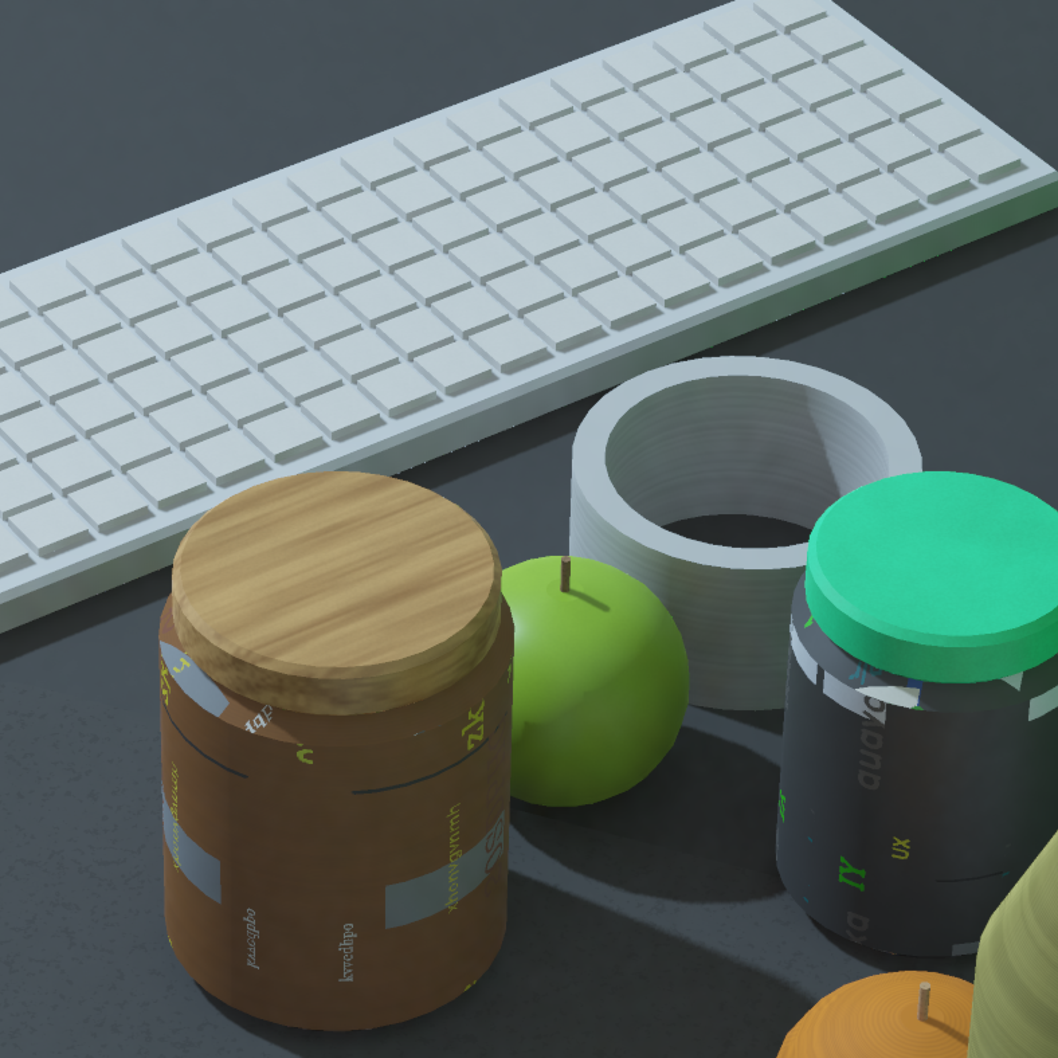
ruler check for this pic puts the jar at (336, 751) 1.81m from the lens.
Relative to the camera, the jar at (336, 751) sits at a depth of 1.81m.
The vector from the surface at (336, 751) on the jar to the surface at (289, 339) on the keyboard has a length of 0.38m.
